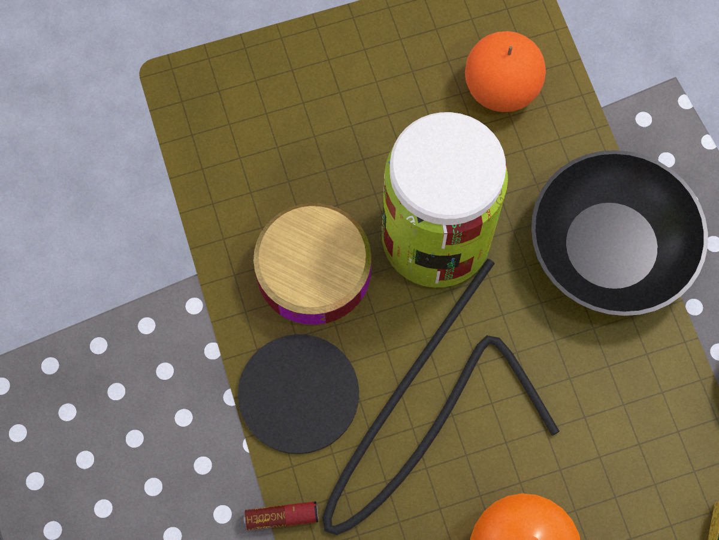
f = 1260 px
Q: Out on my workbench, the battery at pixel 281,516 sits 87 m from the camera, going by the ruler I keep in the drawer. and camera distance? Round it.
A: That 87 m doesn't fit this picture. I'd estimate 87 cm.
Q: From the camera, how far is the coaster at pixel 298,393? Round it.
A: 91 cm.
